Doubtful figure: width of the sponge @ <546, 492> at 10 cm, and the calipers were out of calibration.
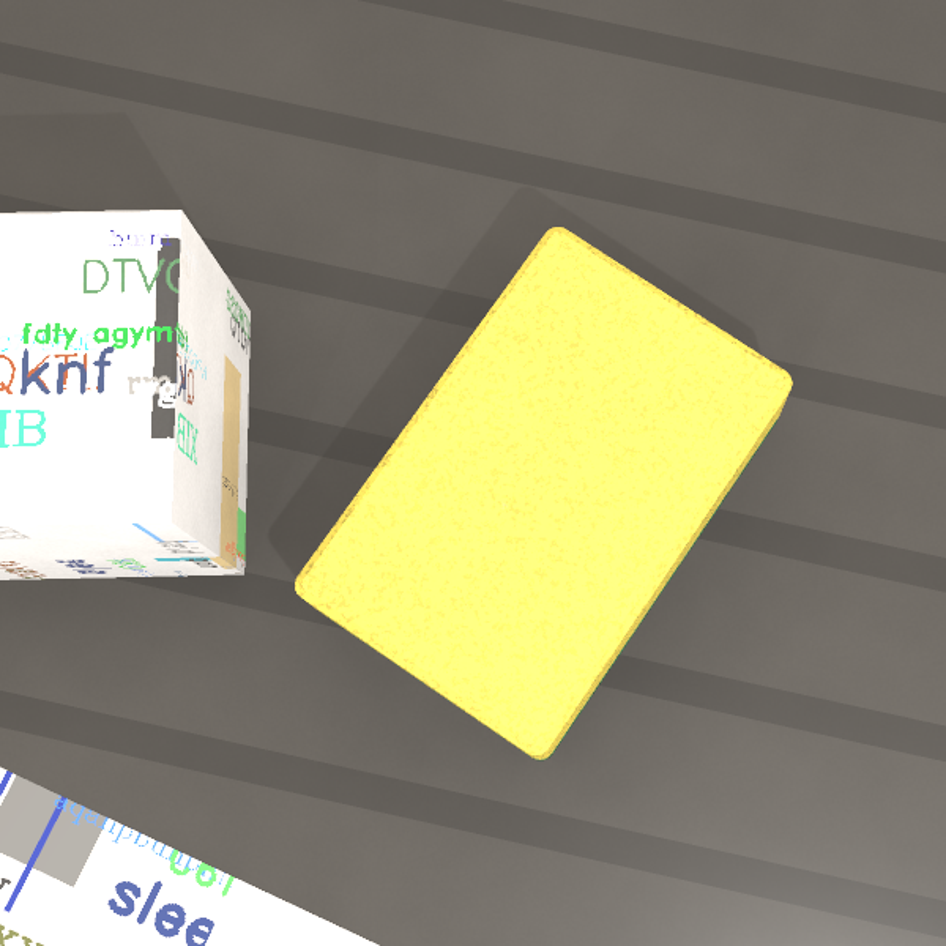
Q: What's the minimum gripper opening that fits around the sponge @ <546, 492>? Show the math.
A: Distance: about 38.4 cm
Edge pixels: (422, 403), (672, 574)
Span in the image = sqrt((672 - 422)^2 + (574 - 403)^2) = 303 px
Focal length: about 1690 px
Actual span = distance * span in the image / focal length = 38.4 * 303 / 1690 = 6.9 cm
